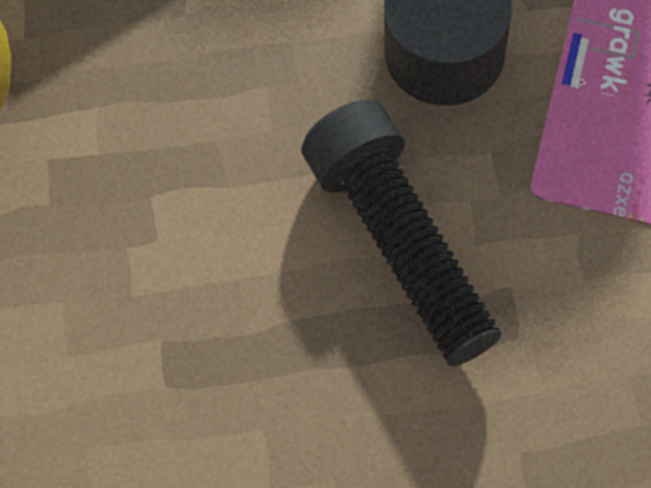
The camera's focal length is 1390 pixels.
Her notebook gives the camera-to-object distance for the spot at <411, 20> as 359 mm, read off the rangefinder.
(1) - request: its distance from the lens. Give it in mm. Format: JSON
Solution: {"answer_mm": 359}
